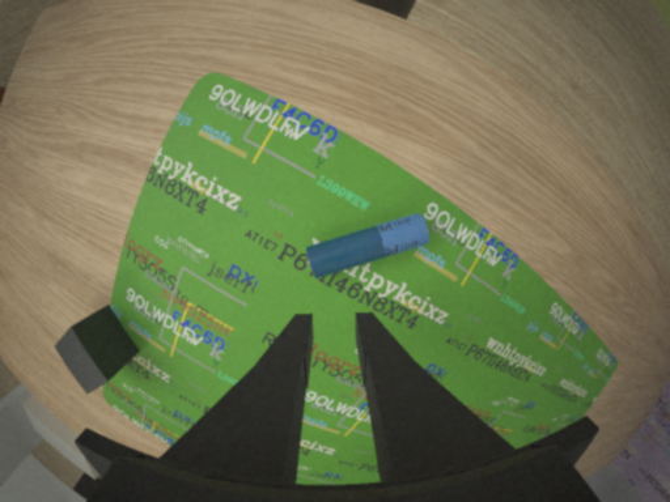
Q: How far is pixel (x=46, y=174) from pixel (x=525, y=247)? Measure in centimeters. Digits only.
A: 39.9
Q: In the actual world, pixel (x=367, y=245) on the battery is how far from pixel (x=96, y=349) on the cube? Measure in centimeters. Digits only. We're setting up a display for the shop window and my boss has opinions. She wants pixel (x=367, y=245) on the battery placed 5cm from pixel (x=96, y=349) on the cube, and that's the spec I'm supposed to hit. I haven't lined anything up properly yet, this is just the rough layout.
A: 19.2
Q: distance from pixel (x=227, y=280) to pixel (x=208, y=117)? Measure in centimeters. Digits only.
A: 10.1
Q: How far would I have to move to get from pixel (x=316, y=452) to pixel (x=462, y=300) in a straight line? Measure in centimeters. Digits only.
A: 17.7
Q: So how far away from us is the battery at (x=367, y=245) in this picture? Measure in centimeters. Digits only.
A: 13.6
